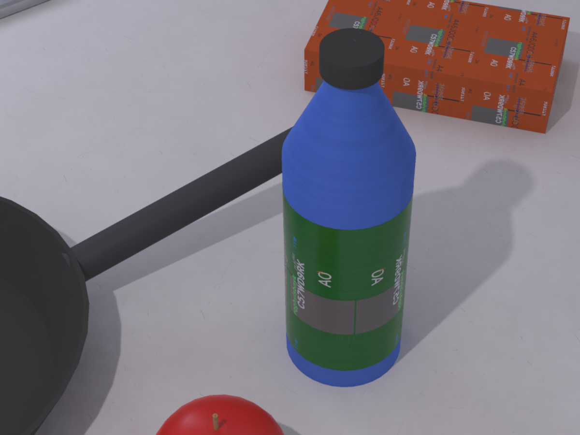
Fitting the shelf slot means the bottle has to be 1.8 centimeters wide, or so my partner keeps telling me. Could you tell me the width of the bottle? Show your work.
Depth ≈ 58.8 cm
Edges: (282, 207), (411, 207)
Size in pixels = 411 - 282 = 129 px
Focal length ≈ 1170 px
Actual size = depth · size in pixels / focal length = 58.8 · 129 / 1170 = 6.5 cm
